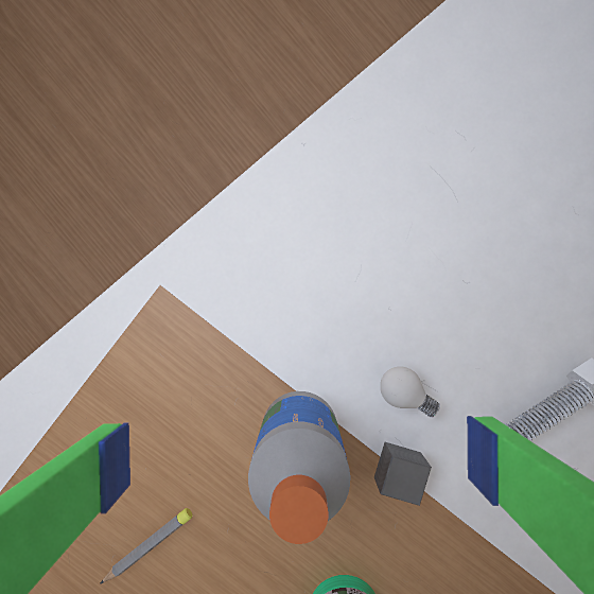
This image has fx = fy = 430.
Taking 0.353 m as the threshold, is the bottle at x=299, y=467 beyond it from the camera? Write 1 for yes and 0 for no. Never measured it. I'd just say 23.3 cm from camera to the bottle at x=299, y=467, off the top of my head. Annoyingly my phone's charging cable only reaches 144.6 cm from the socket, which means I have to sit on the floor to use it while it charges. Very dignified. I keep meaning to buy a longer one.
0

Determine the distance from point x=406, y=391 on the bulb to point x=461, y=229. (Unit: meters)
0.138

